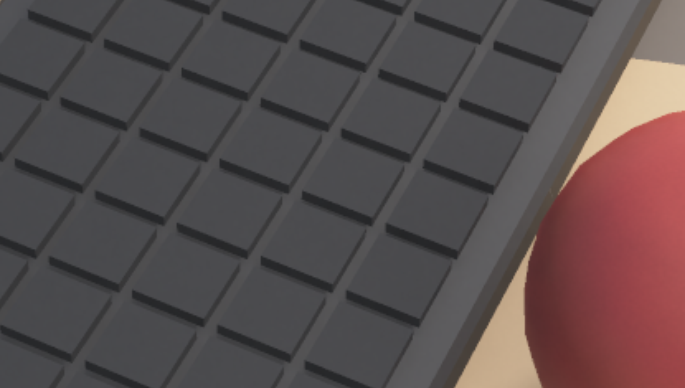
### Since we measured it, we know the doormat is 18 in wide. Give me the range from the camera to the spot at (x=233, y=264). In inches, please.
18 in from the camera.

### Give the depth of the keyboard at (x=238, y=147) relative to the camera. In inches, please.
About 19 in from the camera.

